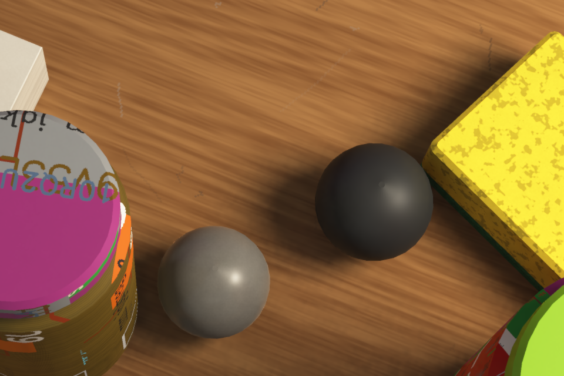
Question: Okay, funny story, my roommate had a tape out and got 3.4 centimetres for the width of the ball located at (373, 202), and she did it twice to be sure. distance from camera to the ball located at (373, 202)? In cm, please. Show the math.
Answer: Actual size ≈ 3.4 cm, as given
Edges: (315, 202), (432, 202)
Size in the image = 432 − 315 = 117 px
Focal length ≈ 1530 px
Distance from the camera = focal length × actual size ÷ size in the image = 1530 × 3.4 ÷ 117 = 44.5 cm
